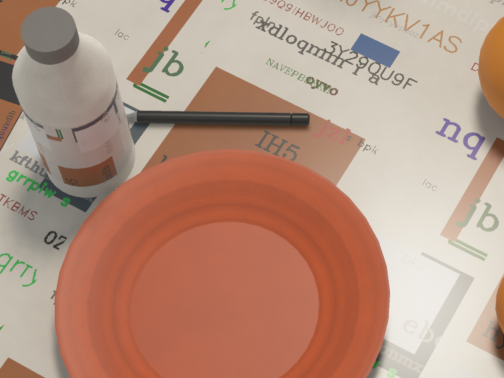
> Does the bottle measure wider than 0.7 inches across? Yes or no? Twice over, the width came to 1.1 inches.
yes
